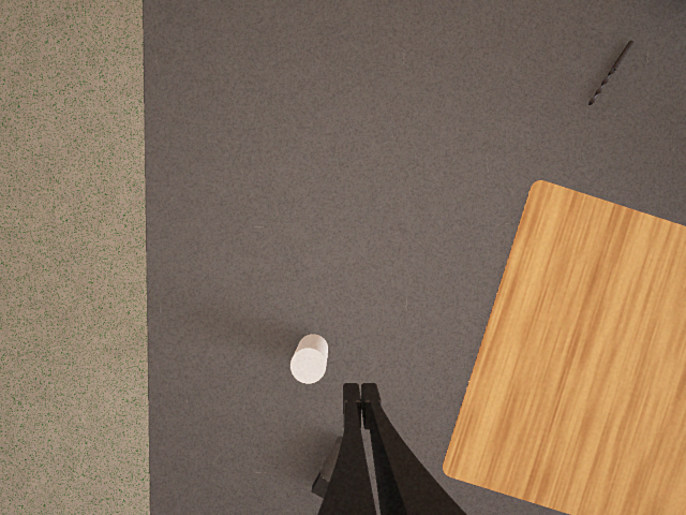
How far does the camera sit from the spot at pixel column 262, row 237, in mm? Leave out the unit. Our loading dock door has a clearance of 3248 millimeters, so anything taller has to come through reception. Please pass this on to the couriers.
318
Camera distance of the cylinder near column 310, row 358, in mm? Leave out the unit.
271
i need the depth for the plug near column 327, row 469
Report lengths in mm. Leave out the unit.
302
